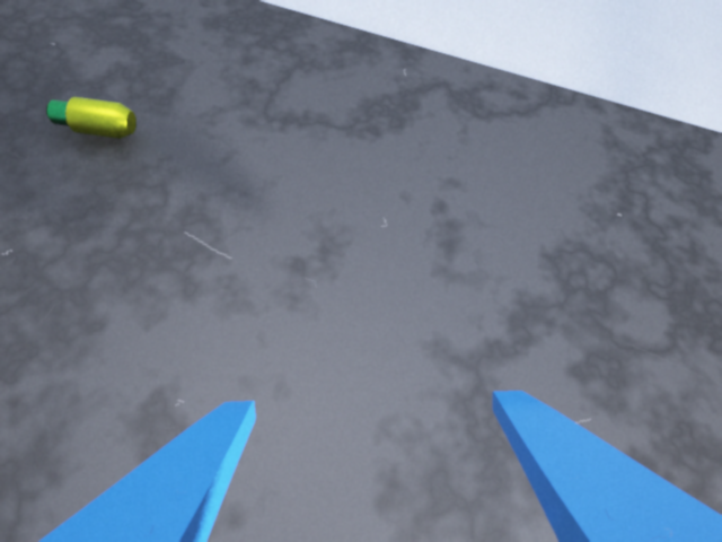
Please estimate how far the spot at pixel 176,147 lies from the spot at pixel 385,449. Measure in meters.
0.205

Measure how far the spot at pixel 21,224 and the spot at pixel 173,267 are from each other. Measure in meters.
0.082

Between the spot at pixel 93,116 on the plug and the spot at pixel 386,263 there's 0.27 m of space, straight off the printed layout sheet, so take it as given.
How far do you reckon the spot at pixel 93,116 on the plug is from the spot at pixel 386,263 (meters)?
0.27

